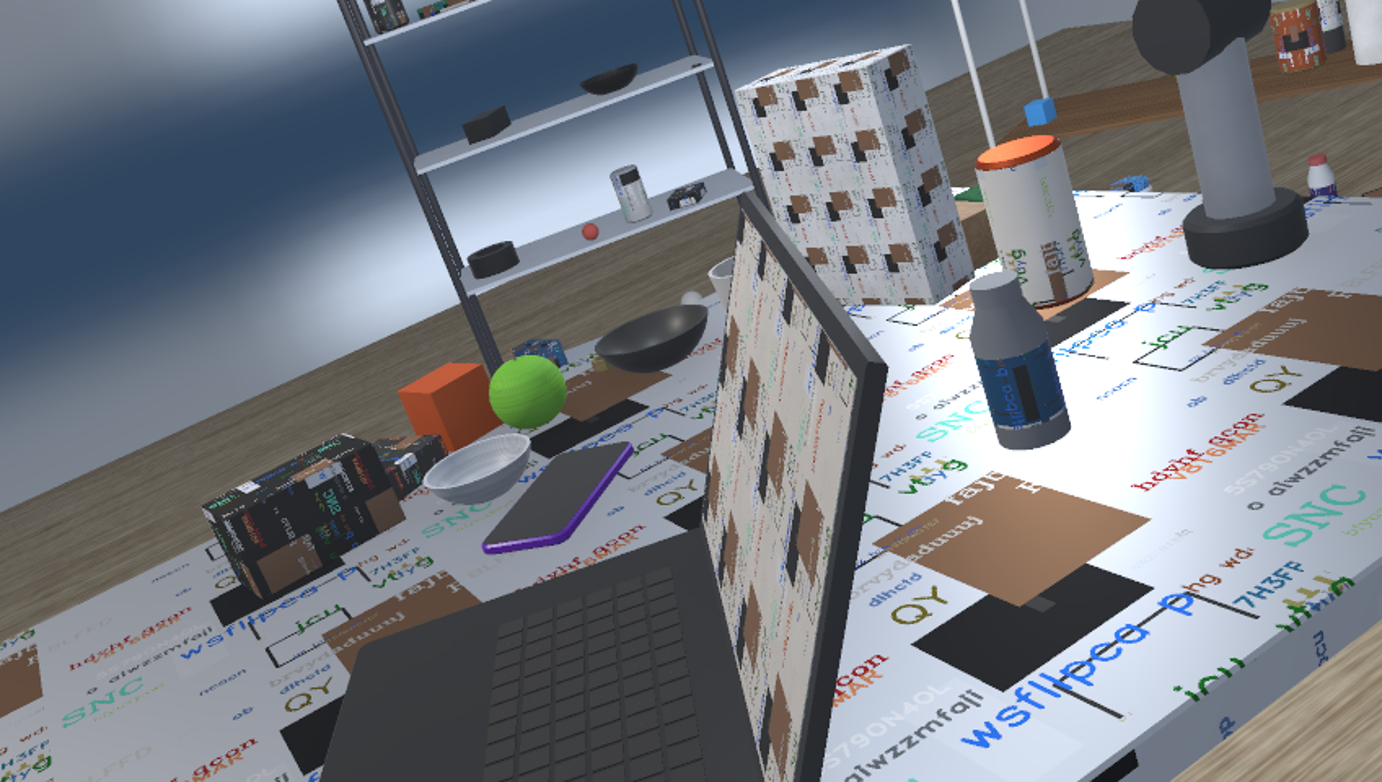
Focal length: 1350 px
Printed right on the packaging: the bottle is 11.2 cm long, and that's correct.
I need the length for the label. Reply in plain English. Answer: The longest visible dimension of the bottle is 11.2 cm.
